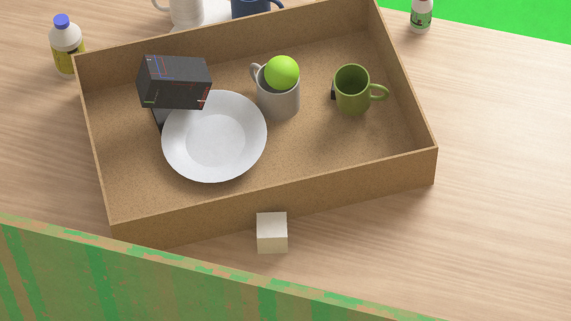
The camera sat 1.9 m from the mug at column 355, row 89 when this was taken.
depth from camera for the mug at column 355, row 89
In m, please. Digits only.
1.9
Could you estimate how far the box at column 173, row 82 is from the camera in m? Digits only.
1.81
